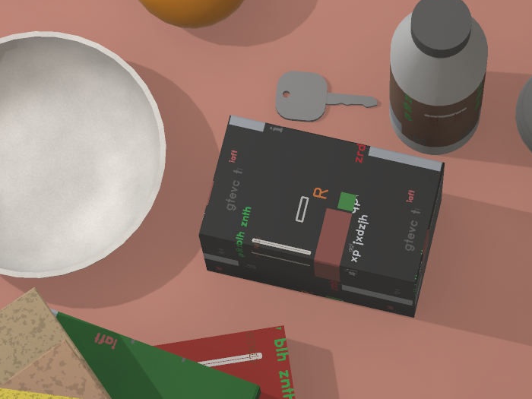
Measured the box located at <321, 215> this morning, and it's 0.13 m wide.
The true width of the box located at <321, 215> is 0.13 m.
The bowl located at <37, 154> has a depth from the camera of 1.63 m.
